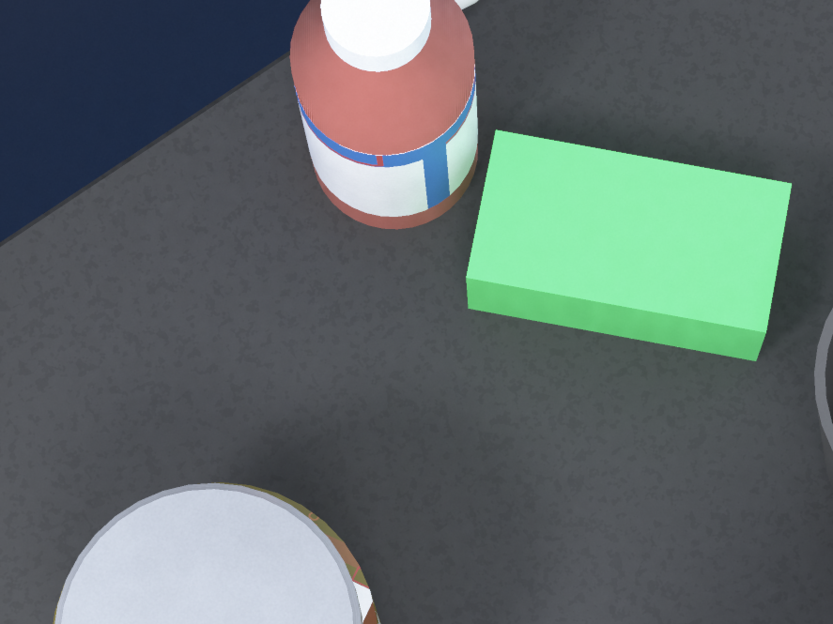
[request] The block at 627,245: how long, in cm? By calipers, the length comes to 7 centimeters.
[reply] 7 centimeters
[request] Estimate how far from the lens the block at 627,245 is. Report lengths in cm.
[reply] about 68.3 centimeters
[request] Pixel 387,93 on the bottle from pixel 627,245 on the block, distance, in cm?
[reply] about 7.9 centimeters
